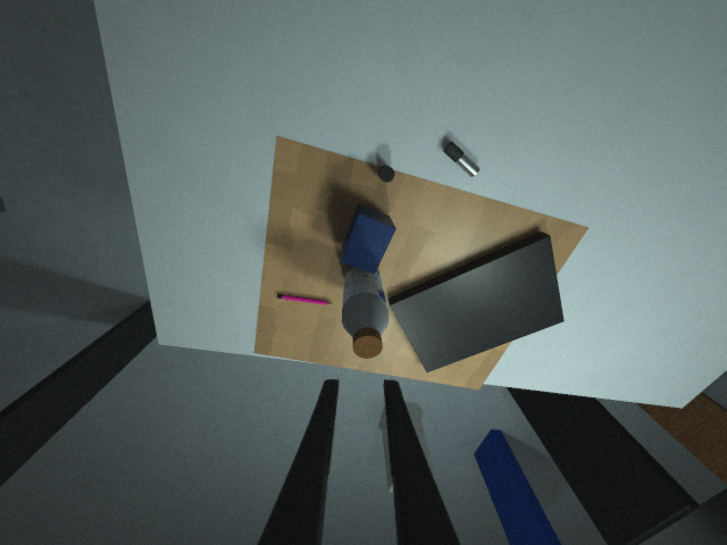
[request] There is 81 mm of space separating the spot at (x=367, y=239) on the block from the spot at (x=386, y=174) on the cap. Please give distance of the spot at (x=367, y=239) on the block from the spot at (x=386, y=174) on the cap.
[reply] 81 mm
